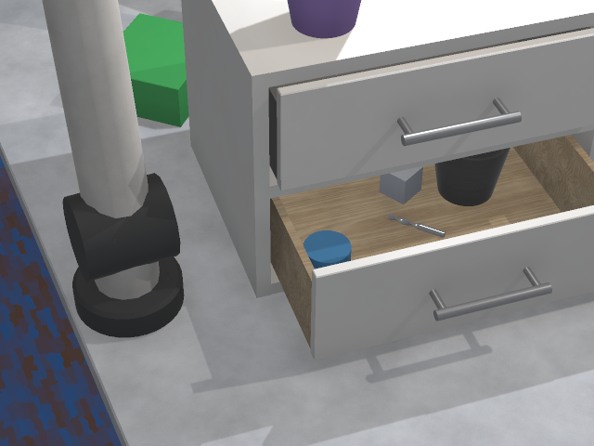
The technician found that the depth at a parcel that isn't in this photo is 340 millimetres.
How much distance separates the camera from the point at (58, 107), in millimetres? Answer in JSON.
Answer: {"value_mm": 1543}
